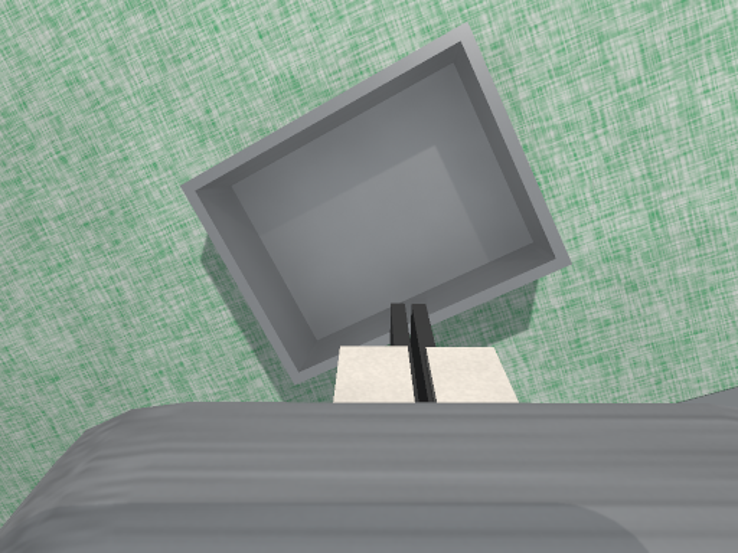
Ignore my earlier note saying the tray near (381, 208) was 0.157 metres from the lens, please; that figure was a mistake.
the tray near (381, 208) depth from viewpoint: 0.262 metres
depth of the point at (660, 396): 0.275 metres
